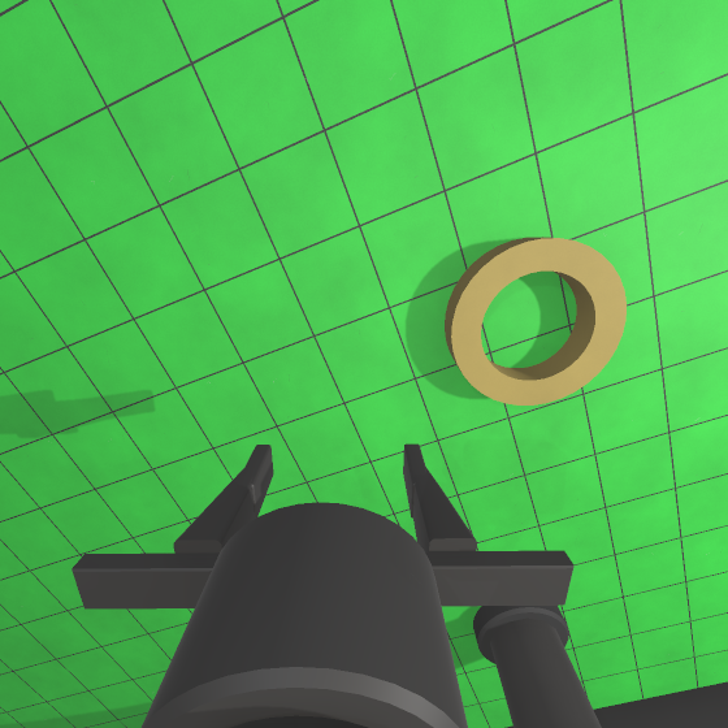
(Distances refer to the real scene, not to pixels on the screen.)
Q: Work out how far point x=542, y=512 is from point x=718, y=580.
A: 202 mm
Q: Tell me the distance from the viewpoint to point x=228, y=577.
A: 76 mm
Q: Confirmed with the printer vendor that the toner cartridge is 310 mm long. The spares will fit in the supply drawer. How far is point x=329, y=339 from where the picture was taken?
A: 279 mm
